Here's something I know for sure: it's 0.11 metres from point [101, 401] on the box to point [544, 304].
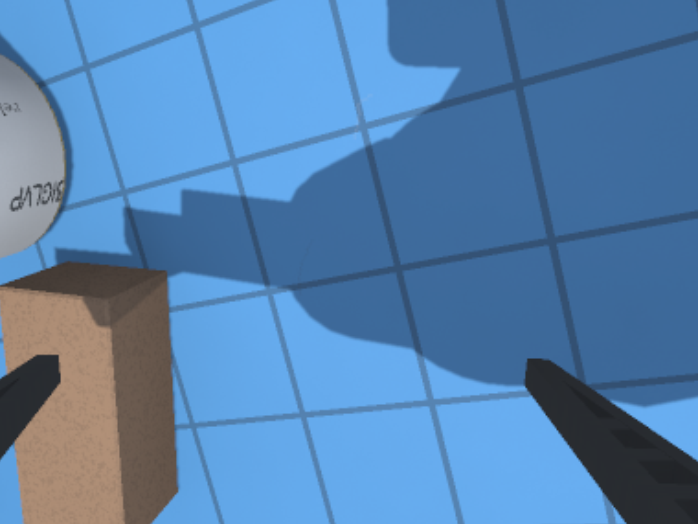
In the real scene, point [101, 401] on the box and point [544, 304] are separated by 0.11 metres, point to point.
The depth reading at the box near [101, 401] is 0.146 metres.
